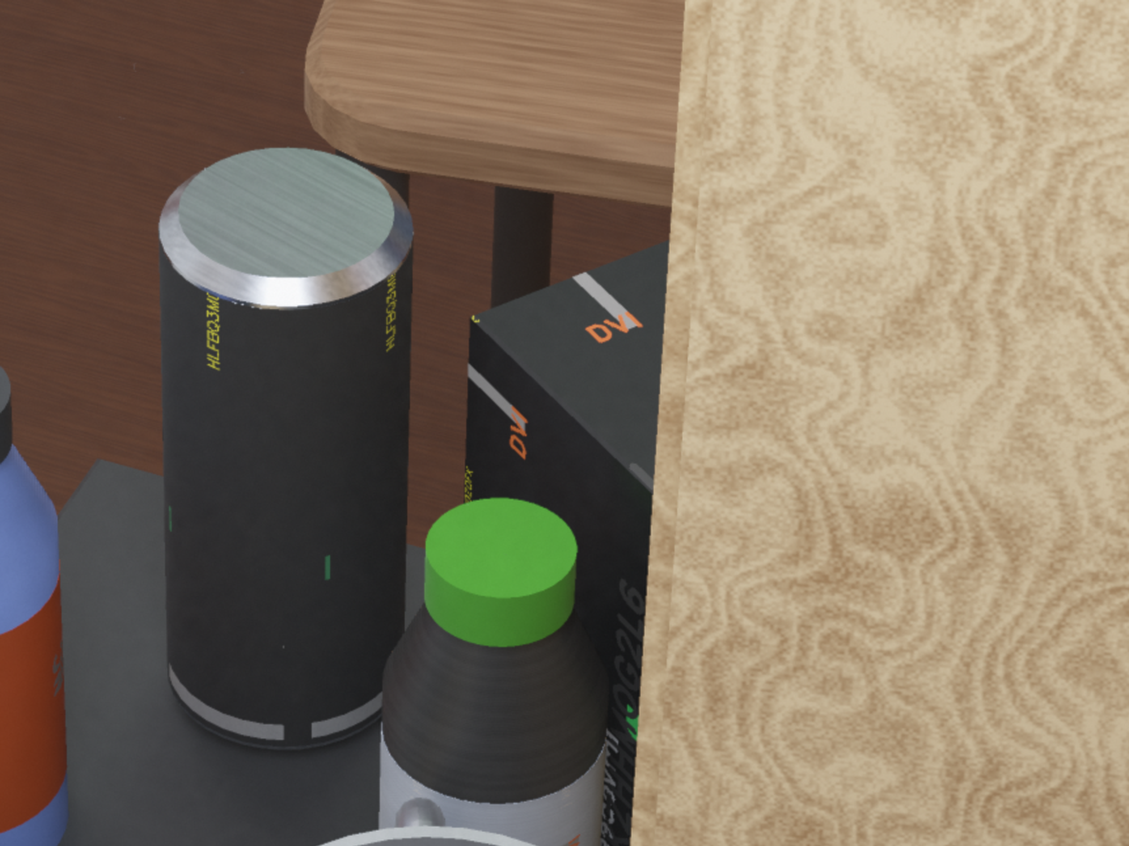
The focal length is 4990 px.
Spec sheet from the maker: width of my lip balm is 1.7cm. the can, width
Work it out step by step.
Distance ≈ 107.1 cm
Edges: (163, 449), (407, 449)
Size in pixels = 407 - 163 = 244 px
Physical size = distance · size in pixels / focal length = 107.1 · 244 / 4990 = 5.2 cm
